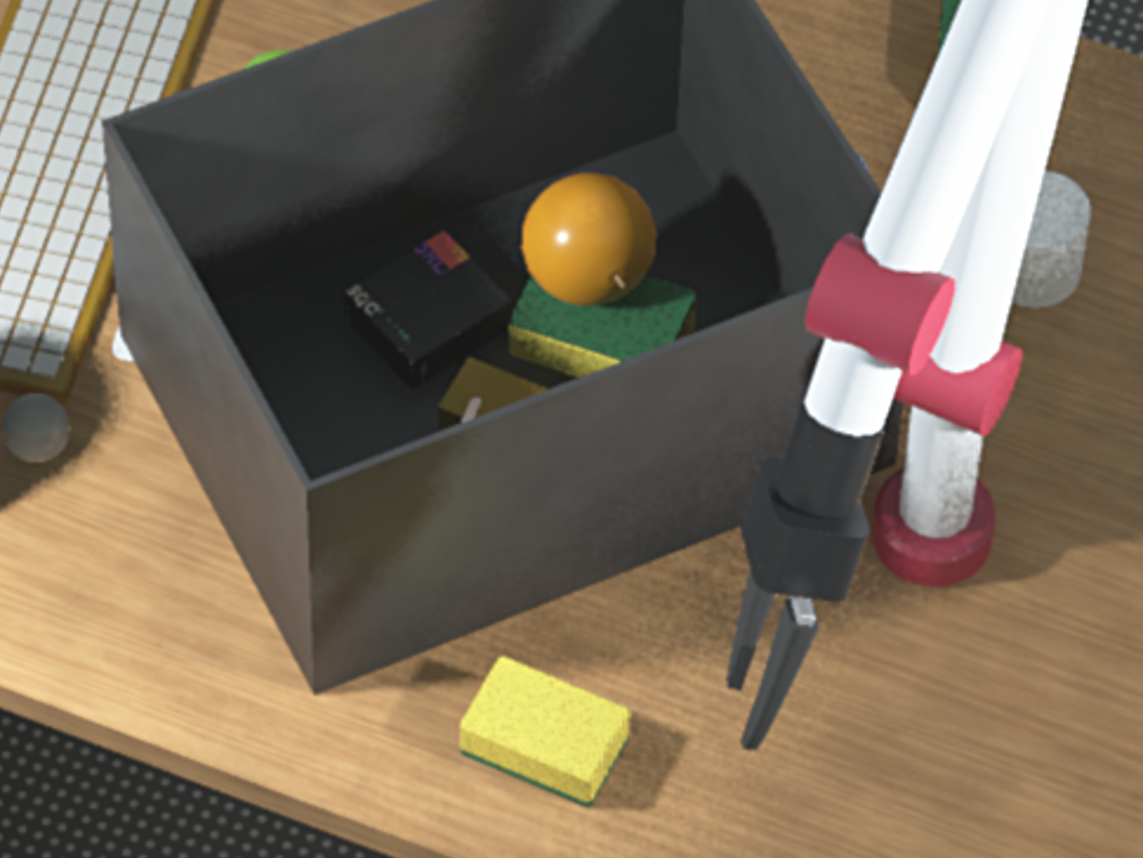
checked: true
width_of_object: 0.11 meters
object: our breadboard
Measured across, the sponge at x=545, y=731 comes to 0.06 meters.
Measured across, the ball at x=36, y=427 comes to 0.04 meters.
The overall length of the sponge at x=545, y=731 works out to 0.09 meters.
